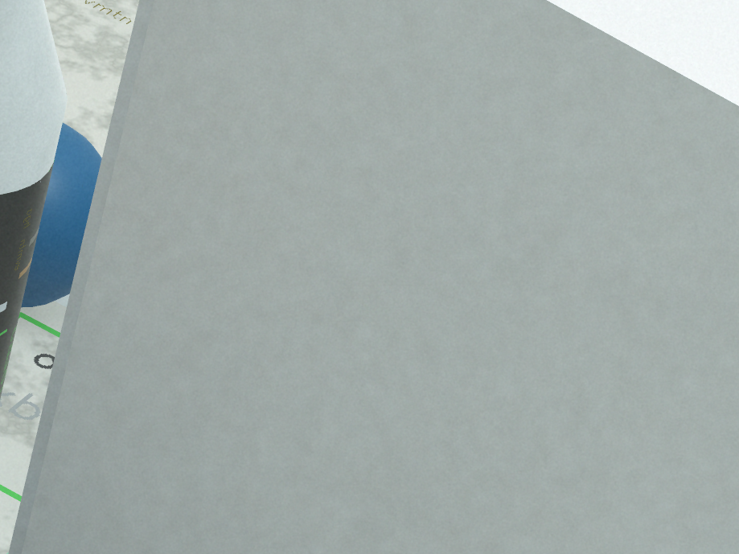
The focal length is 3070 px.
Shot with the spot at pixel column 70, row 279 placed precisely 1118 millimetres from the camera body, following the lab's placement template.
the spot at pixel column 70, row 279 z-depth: 1118 millimetres
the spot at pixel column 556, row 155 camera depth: 596 millimetres
